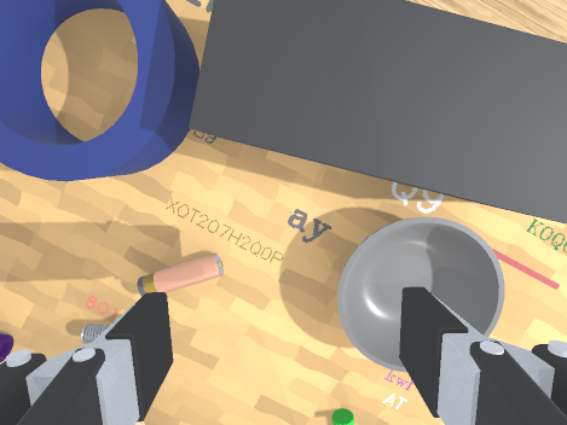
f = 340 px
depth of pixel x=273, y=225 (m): 0.209
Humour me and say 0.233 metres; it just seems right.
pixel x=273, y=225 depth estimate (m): 0.209
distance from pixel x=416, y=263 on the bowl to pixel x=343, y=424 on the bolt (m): 0.112
